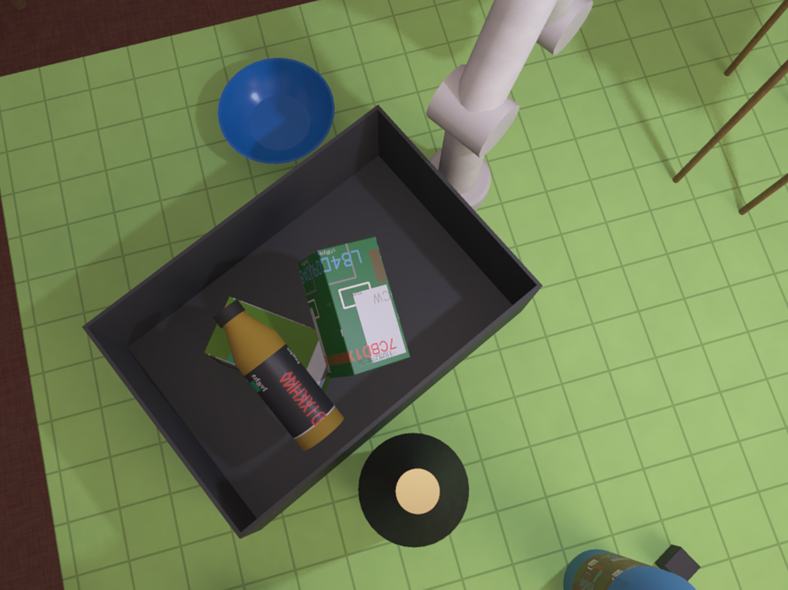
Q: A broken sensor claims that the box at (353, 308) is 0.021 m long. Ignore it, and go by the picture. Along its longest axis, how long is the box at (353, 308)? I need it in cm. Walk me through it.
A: Distance: about 70.3 cm
Edges: (334, 246), (370, 369)
Size in the image = sqrt((370 - 334)^2 + (369 - 246)^2) = 128 px
Focal length: about 740 px
True size = distance * size in the image / focal length = 70.3 * 128 / 740 = 12.2 cm
